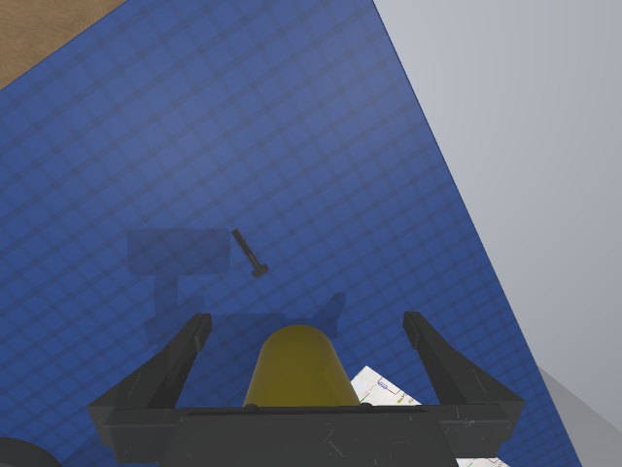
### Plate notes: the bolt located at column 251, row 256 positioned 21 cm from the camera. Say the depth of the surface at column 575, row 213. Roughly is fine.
Roughly 123 cm.

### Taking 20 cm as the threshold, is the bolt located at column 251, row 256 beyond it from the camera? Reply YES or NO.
YES.

